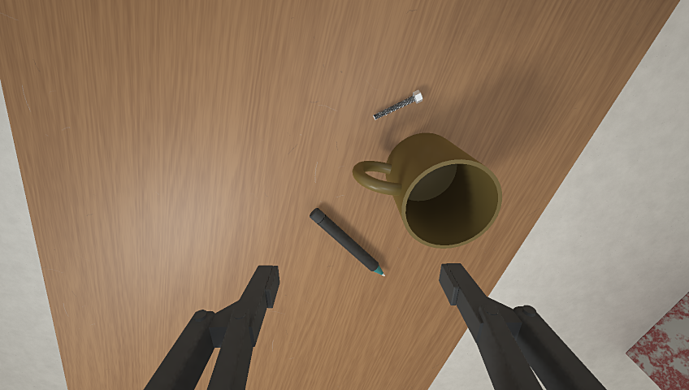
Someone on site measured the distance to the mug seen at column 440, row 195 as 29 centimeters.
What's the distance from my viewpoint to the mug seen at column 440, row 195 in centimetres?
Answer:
29 centimeters
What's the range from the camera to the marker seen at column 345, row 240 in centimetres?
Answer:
~30.5 centimeters
